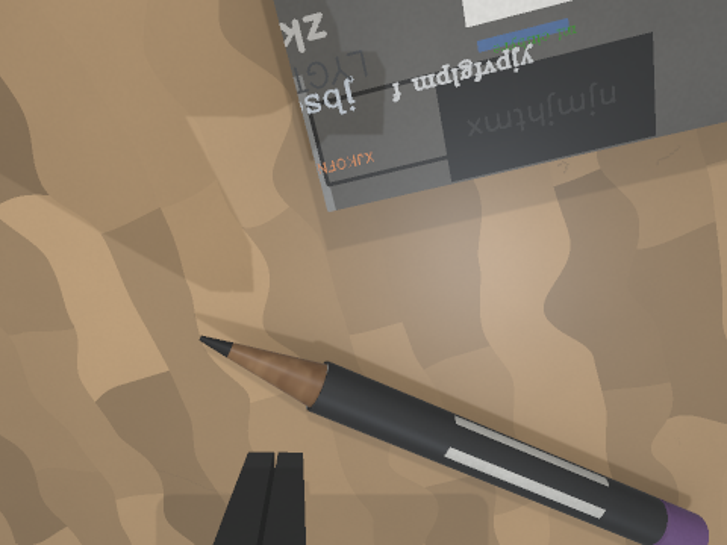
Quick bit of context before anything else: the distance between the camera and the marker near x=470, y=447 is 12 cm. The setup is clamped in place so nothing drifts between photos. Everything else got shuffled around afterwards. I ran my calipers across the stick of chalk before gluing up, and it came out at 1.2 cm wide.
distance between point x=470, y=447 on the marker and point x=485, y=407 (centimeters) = 1
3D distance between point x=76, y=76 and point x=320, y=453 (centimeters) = 9
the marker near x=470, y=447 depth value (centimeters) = 12
